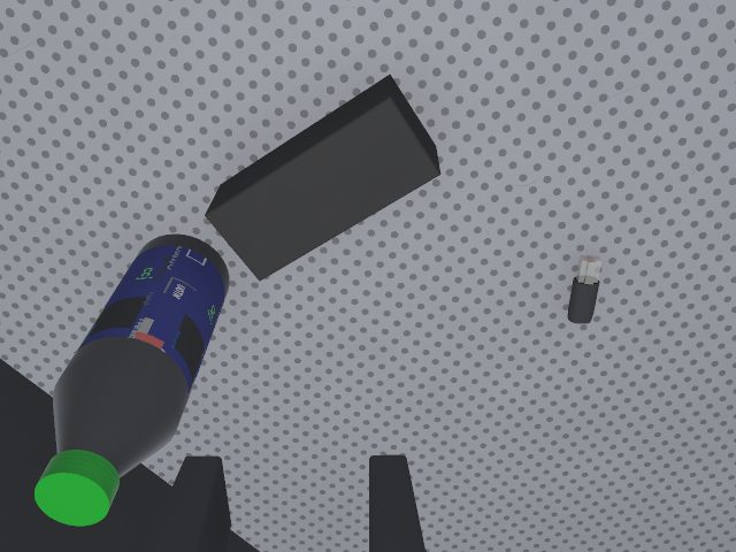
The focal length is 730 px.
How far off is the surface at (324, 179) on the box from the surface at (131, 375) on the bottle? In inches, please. Estimated: 5.3 inches.
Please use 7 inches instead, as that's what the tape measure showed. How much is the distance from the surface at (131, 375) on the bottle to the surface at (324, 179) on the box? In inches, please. It's 7 inches.
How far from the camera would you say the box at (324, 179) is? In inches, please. It's 19.6 inches away.
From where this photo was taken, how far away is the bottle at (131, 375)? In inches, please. The camera is 17.2 inches from the bottle at (131, 375).
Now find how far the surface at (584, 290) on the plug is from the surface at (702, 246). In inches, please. I get 3.9 inches.
